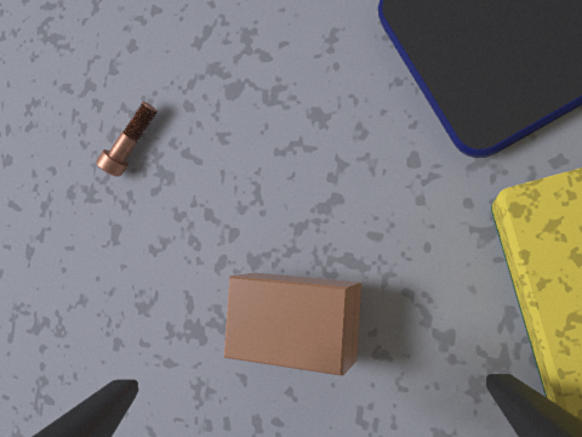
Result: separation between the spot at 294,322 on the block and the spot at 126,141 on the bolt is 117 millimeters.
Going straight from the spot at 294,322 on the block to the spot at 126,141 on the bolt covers 117 millimeters.
